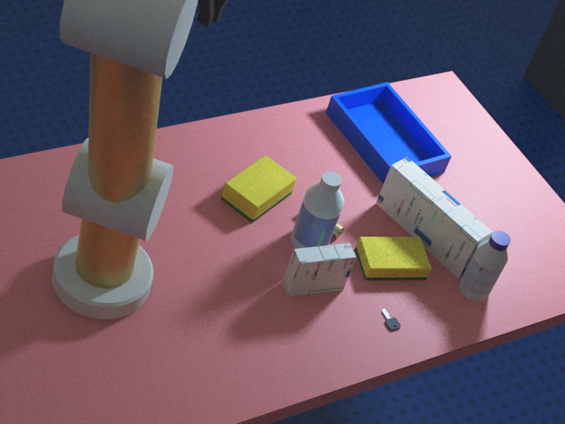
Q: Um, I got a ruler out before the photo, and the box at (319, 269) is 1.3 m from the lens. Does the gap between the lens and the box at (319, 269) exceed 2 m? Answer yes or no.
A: No.
